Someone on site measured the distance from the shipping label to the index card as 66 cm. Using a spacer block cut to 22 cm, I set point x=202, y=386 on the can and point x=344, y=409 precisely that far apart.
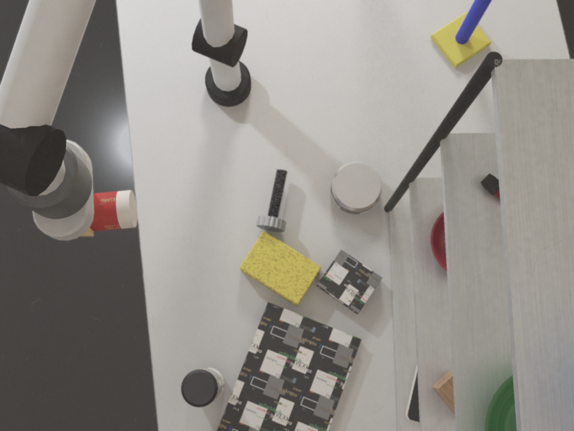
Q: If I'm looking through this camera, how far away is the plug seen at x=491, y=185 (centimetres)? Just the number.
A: 64.8
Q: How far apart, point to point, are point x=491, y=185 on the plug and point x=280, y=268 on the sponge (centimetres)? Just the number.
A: 39
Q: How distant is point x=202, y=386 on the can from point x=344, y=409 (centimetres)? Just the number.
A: 22
